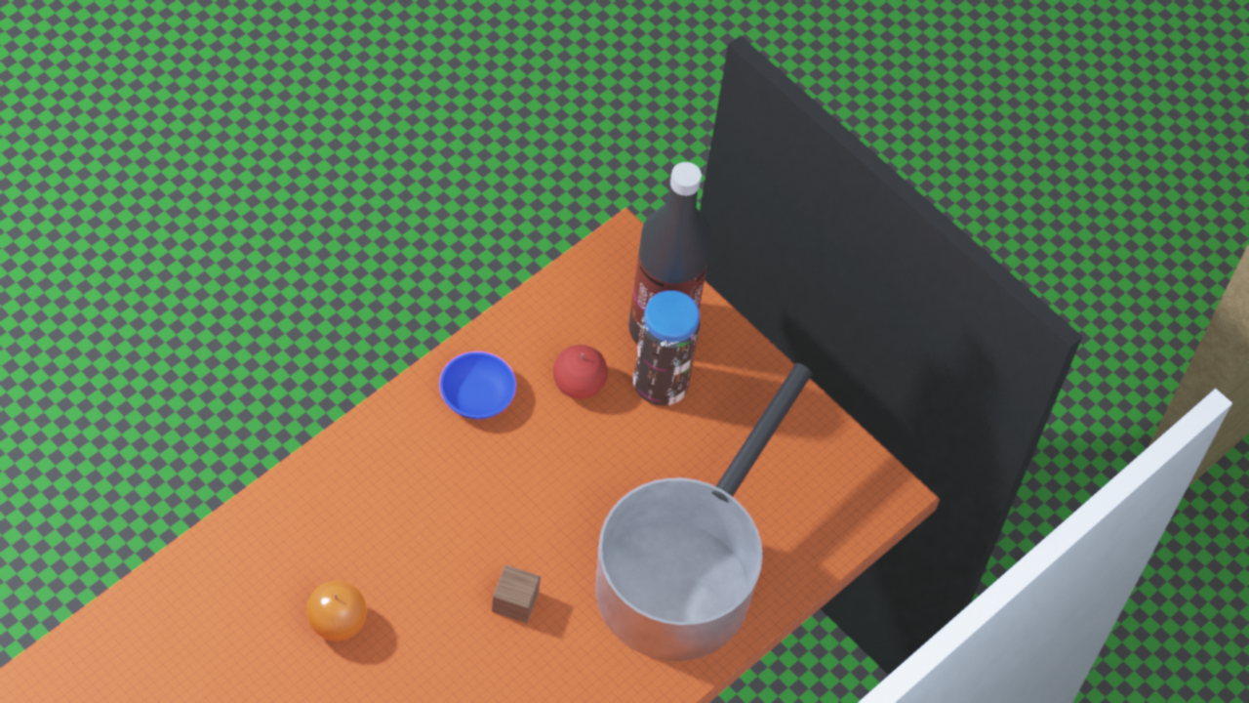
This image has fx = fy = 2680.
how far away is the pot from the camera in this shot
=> approx. 2.88 meters
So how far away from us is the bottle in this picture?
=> approx. 2.84 meters
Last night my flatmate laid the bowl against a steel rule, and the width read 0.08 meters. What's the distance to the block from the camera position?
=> approx. 2.74 meters
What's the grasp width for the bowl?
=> 0.08 meters
